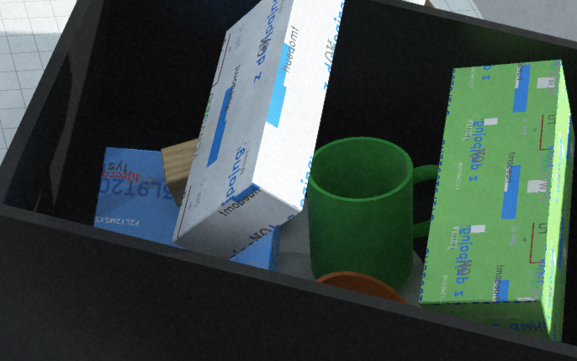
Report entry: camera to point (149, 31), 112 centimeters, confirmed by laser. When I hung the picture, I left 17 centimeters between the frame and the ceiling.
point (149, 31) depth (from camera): 112 centimeters
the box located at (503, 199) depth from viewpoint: 94 centimeters
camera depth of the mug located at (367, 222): 100 centimeters
